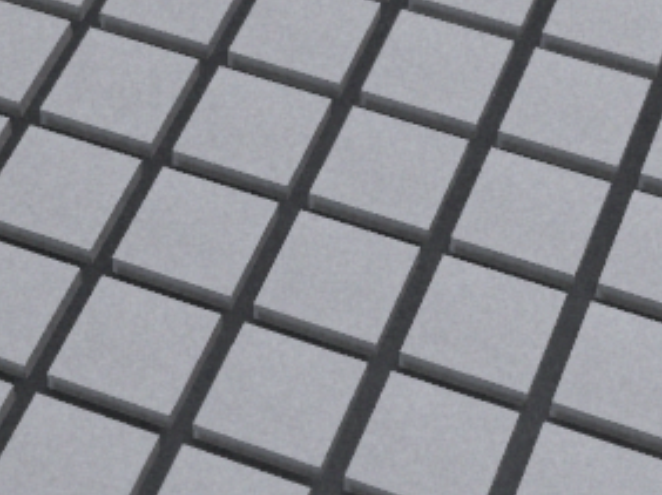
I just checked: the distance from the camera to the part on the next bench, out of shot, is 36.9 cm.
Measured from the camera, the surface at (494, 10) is 28.9 cm away.
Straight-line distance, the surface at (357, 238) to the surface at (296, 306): 1.3 cm.
